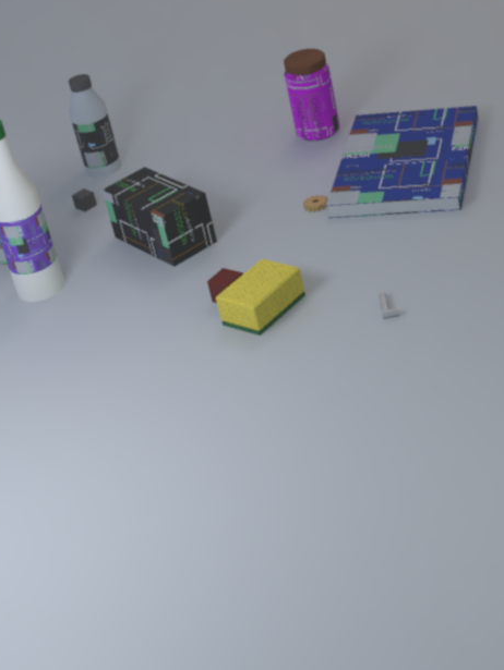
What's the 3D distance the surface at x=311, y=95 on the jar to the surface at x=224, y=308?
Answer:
0.45 m
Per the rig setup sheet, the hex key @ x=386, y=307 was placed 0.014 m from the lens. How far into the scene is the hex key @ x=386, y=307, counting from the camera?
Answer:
Roughly 1.73 m. The 0.014 m figure must have the wrong number or unit.
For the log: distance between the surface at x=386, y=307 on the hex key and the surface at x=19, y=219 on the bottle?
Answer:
0.46 m
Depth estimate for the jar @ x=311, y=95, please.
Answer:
2.08 m
